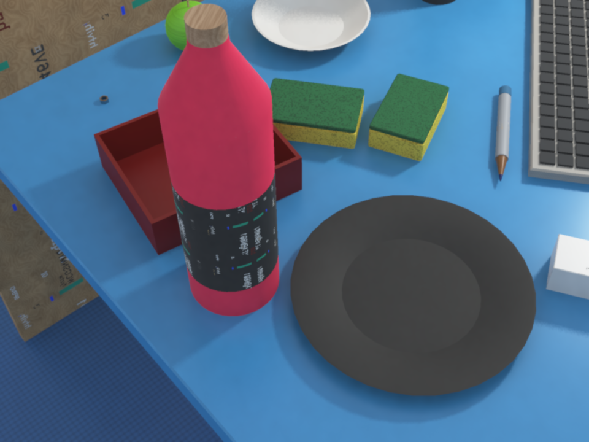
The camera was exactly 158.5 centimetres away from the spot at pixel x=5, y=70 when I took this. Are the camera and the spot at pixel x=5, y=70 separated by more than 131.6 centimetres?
Yes.
